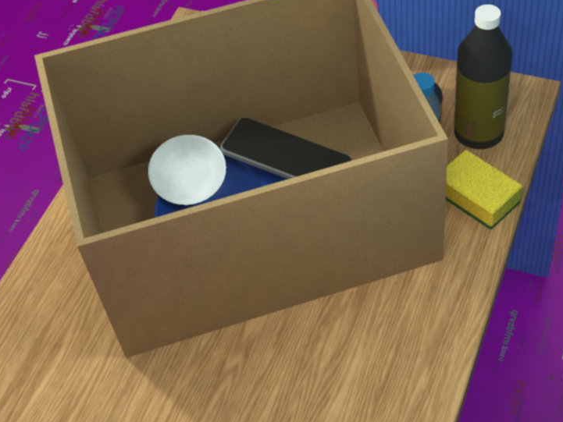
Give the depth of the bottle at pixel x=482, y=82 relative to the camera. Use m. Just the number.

1.27

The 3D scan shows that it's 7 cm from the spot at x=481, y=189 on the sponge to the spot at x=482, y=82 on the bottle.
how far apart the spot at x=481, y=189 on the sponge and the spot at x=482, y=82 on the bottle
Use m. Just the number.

0.07

